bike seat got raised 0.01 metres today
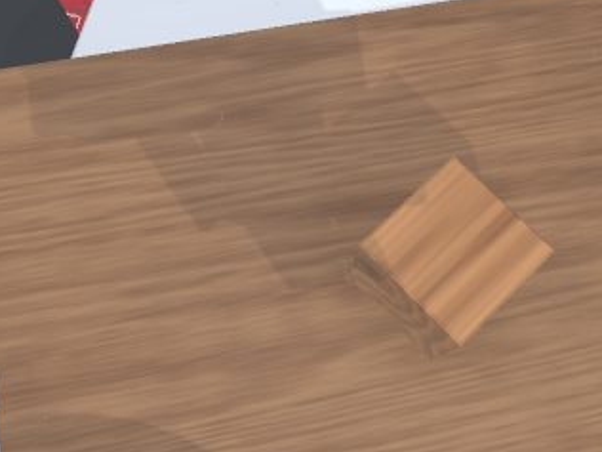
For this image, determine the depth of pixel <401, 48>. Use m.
0.232
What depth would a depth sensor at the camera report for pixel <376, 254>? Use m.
0.161
